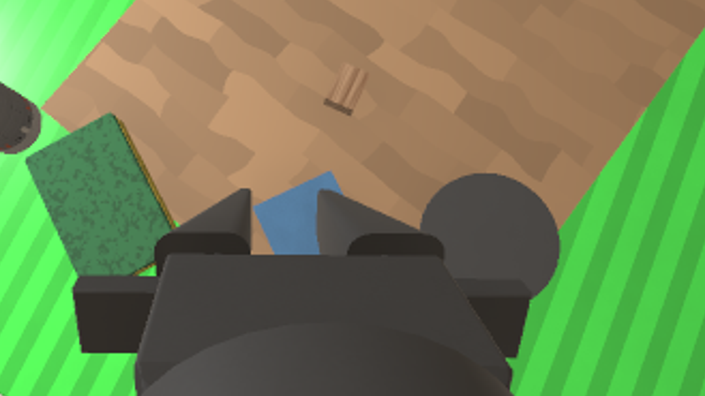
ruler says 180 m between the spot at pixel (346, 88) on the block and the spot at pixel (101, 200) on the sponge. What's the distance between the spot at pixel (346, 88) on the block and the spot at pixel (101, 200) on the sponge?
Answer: 180 m can't be right. It looks like about 181 millimeters.
